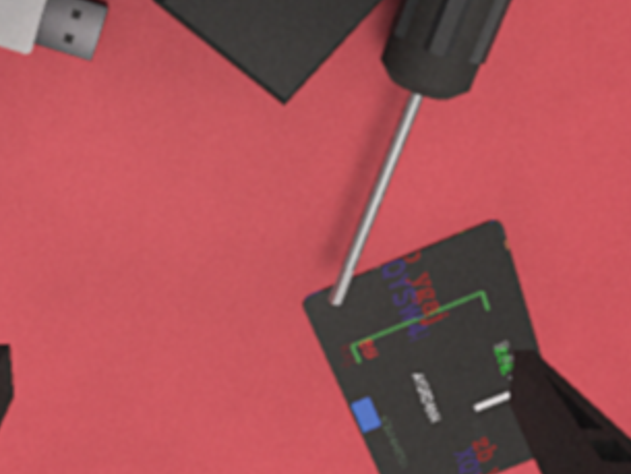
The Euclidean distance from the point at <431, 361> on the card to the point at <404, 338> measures 1.2 cm.
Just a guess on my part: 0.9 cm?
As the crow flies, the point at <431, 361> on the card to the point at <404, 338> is 1.2 cm.
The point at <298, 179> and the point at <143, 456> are 9.1 cm apart.
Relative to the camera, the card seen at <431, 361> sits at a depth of 24 cm.
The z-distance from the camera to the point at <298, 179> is 20.3 cm.
